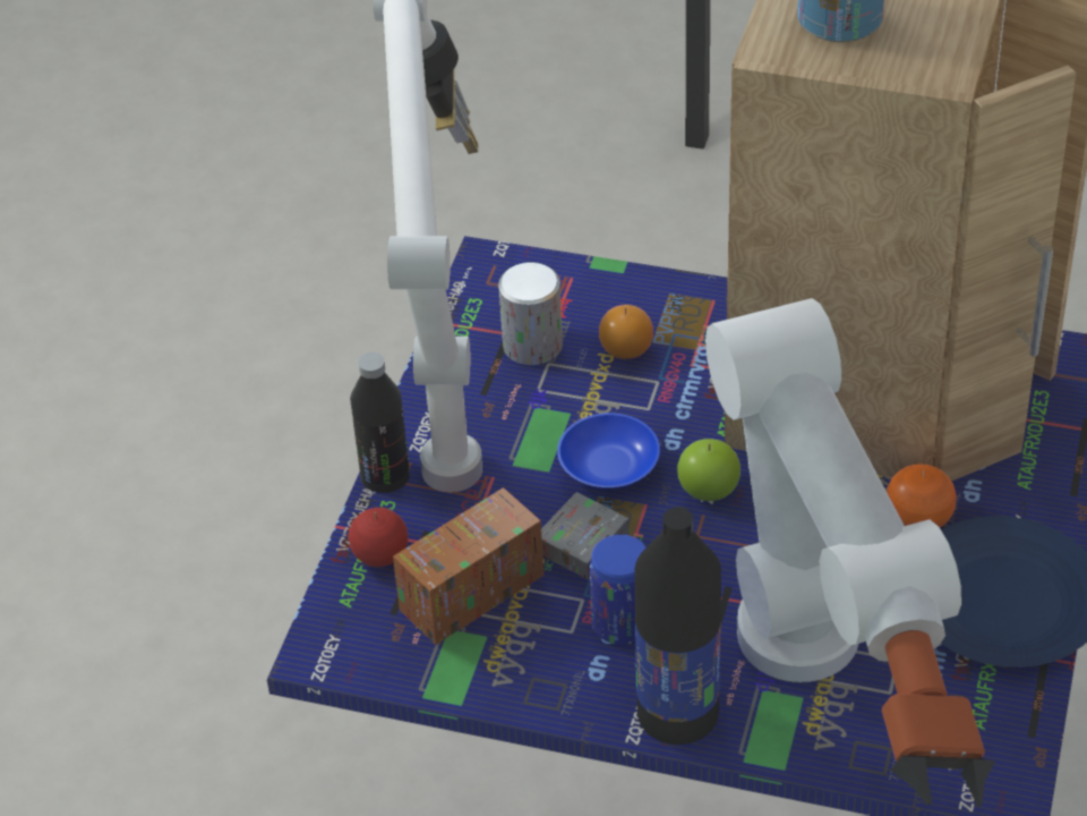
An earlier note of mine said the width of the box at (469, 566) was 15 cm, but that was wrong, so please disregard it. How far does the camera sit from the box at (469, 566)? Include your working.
Actual size ≈ 11.2 cm
Opposite edges: (444, 525), (496, 606)
Size in pixels = √((496 - 444)² + (606 - 525)²) = 96 px
Focal length ≈ 2480 px
Distance = focal length × actual size / size in pixels = 2480 × 11.2 / 96 = 289.3 cm
